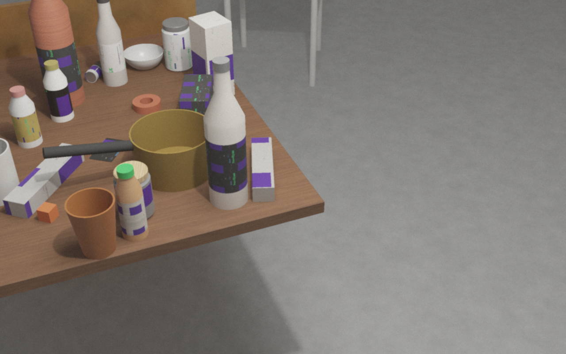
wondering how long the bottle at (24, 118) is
14 centimetres or so.
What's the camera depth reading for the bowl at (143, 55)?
Somewhere near 184 centimetres.
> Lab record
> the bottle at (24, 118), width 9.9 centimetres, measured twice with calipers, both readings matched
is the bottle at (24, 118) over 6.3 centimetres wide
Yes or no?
yes
